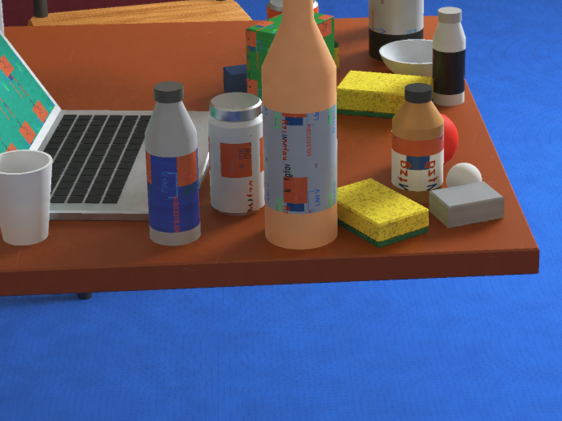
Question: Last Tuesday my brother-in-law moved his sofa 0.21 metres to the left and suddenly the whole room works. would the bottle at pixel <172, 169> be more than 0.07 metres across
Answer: no

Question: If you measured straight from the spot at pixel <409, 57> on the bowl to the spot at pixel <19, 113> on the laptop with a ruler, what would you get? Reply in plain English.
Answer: 0.56 metres

